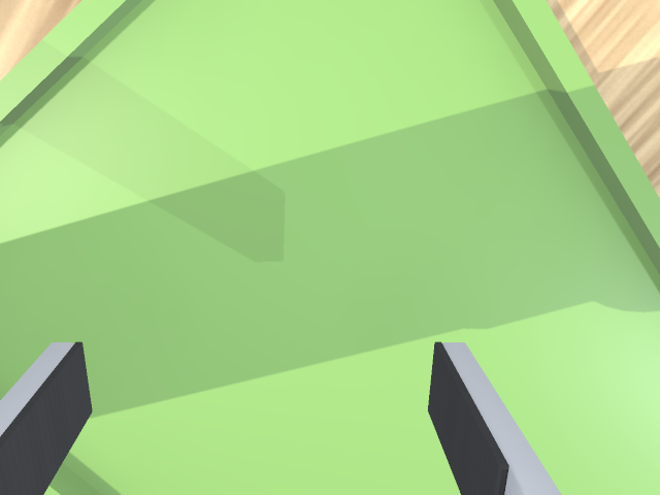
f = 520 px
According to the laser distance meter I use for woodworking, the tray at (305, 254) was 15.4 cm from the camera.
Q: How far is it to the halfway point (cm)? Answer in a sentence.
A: Going by the figure you gave, it's 7.7 cm.
